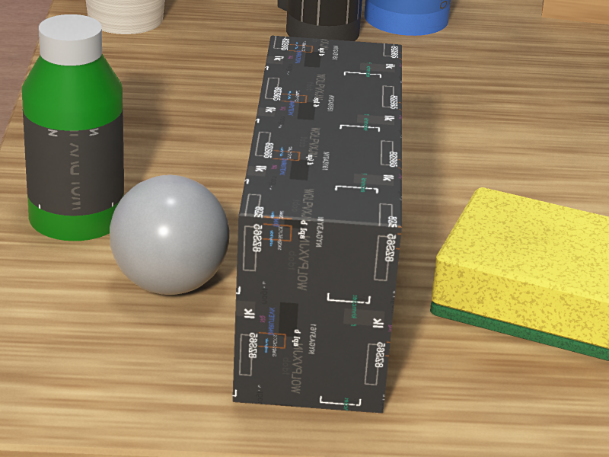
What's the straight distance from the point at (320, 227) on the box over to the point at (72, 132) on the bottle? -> Approx. 175 millimeters.
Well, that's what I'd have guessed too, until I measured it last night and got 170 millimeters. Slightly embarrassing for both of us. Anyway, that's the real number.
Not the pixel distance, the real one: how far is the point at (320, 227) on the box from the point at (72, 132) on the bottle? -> 170 millimeters.
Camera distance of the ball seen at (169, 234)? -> Approx. 668 millimeters.
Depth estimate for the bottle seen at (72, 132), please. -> Approx. 705 millimeters.
